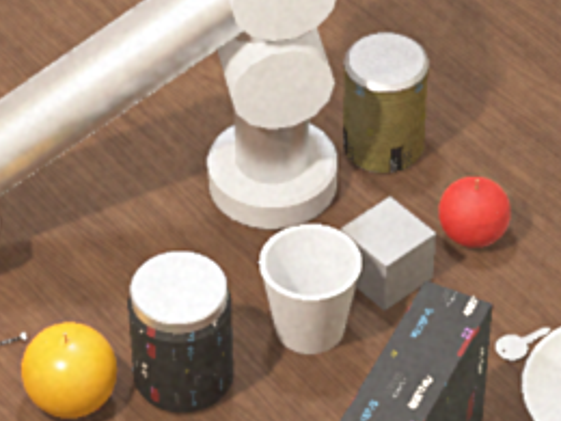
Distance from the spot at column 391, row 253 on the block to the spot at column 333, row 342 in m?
~0.09 m.
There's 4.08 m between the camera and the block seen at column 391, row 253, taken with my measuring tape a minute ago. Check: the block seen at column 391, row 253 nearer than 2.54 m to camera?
No.
